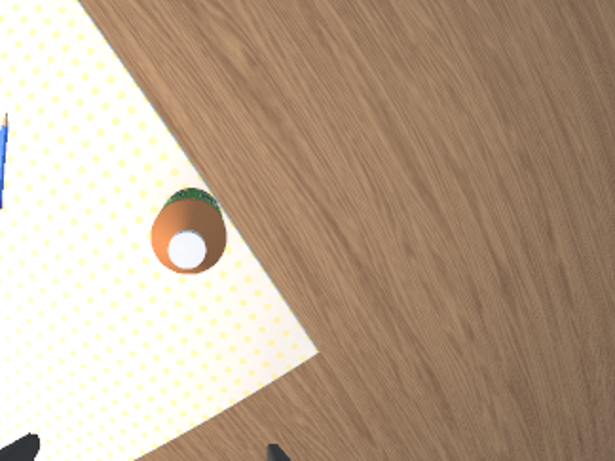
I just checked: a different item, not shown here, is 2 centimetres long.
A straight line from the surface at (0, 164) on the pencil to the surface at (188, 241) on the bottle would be 29 centimetres long.
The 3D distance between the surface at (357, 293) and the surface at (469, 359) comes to 48 centimetres.
